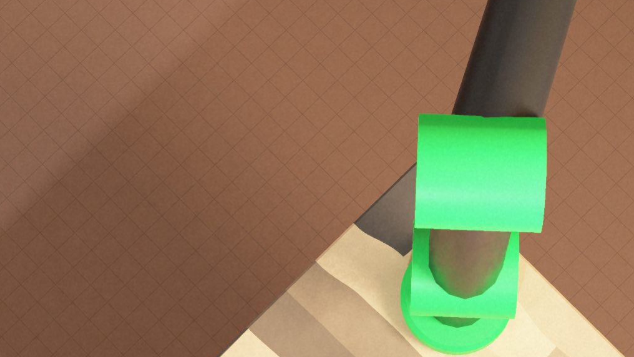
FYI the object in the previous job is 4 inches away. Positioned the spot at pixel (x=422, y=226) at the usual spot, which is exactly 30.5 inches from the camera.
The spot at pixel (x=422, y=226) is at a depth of 30.5 inches.
